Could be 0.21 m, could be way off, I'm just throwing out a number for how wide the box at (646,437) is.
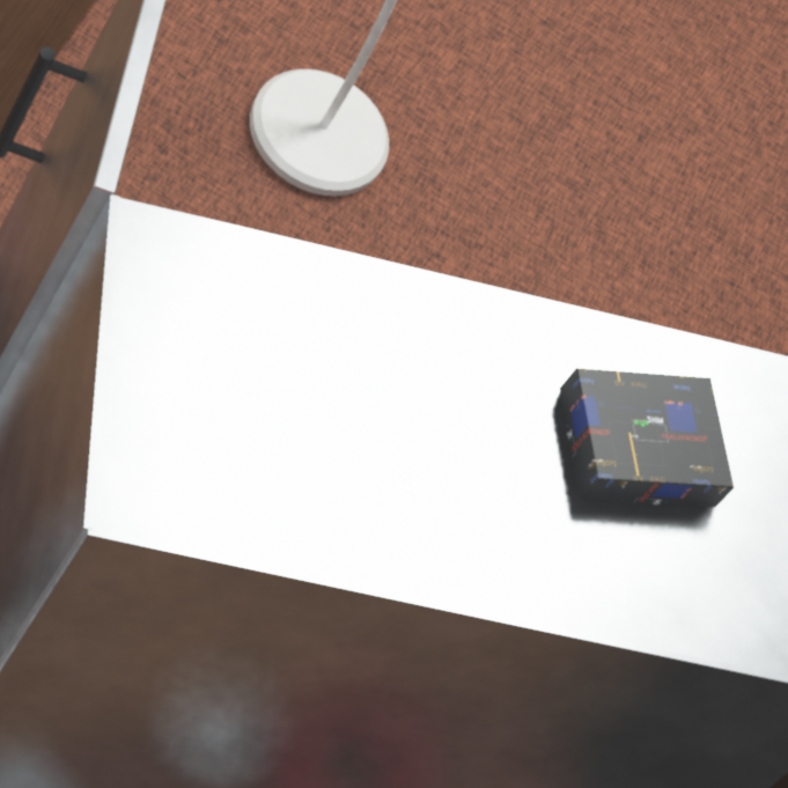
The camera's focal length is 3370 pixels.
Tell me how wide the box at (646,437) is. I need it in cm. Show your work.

Distance from the camera ≈ 204.7 cm
Opposite edges: (567, 432), (724, 442)
Size in the image = √((724 - 567)² + (442 - 432)²) = 157 px
Real size = distance from the camera · size in the image / focal length = 204.7 · 157 / 3370 = 9.5 cm
